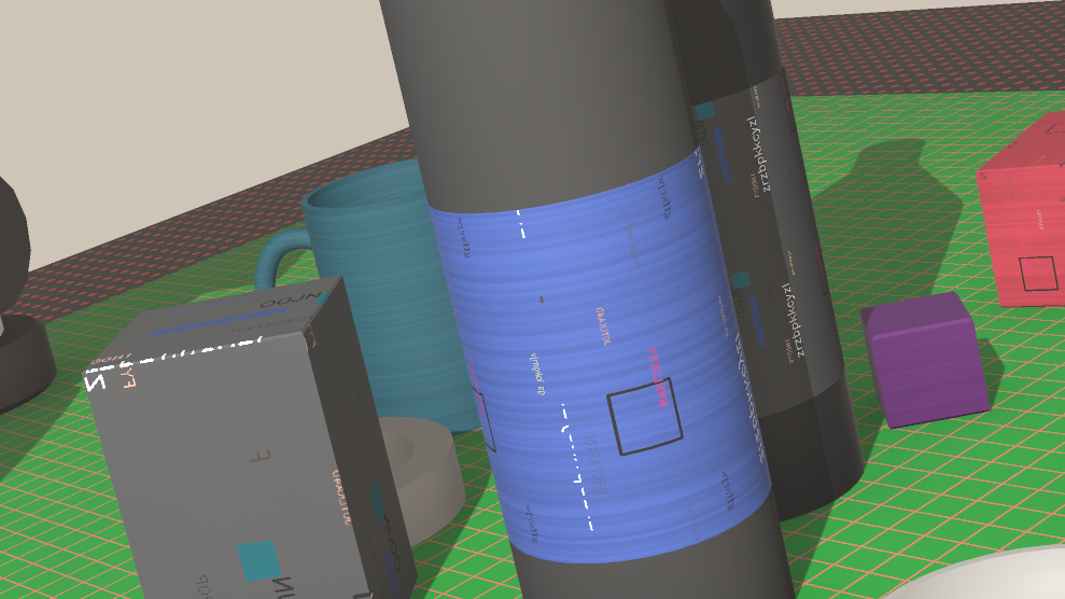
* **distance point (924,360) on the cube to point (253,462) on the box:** 27 cm.
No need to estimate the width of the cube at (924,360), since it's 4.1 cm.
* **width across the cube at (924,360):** 4.1 cm.
